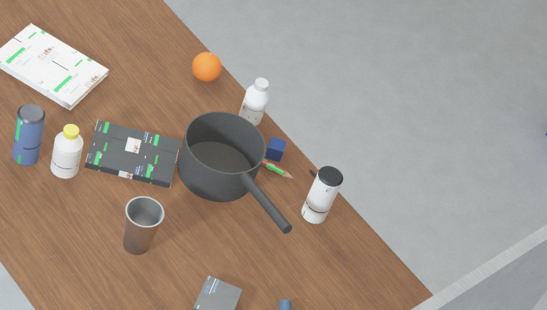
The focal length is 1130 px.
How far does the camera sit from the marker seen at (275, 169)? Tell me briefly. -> About 2.41m from the camera.
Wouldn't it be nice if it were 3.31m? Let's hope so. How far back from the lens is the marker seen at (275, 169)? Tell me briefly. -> 2.41m or so.
